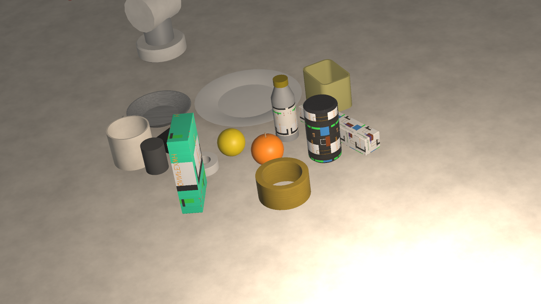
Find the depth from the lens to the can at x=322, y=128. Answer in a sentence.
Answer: Along the camera's viewing axis, the can at x=322, y=128 is 169 centimetres out.
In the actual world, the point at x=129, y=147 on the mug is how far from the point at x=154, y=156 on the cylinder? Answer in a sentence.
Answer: As the crow flies, the point at x=129, y=147 on the mug to the point at x=154, y=156 on the cylinder is 6 centimetres.
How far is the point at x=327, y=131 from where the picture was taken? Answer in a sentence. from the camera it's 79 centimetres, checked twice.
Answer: The distance between the lens and the point at x=327, y=131 is 79 centimetres.
